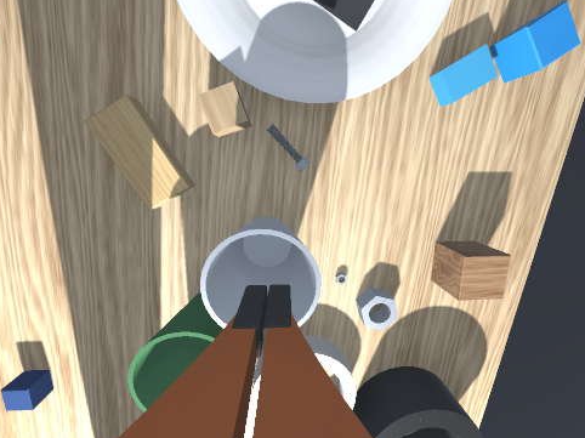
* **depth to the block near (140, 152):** 7.3 inches
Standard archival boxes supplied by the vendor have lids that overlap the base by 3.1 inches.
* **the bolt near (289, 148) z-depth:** 7.9 inches
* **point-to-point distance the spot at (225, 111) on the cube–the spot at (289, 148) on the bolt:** 2.2 inches
